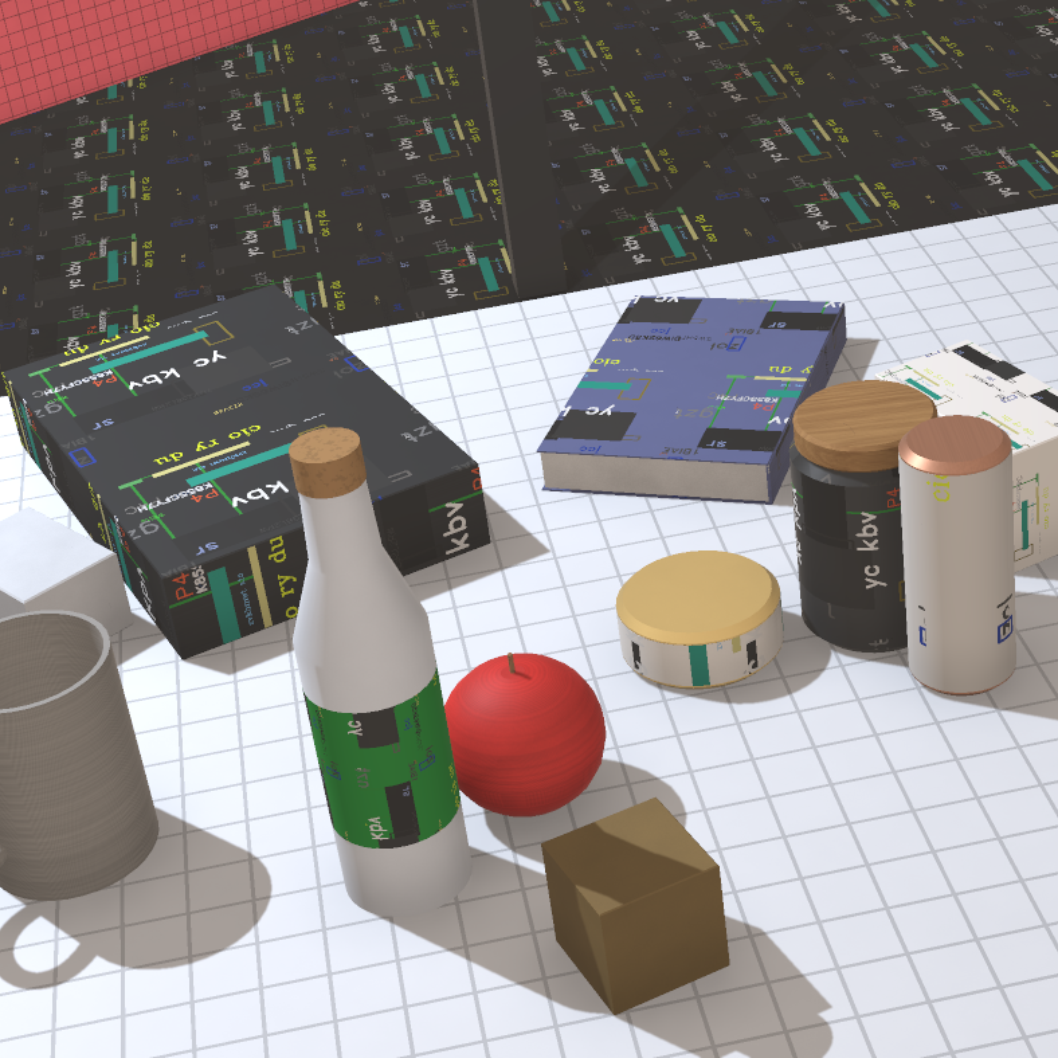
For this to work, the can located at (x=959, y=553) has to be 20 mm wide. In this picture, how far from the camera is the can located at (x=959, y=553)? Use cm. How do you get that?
Actual size ≈ 5.1 cm
Edge pixels: (903, 556), (1012, 553)
Apparent size = √((1012 - 903)² + (556 - 553)²) = 109 px
Focal length ≈ 2320 px
Depth = focal length × actual size / apparent size = 2320 × 5.1 / 109 = 108.6 cm
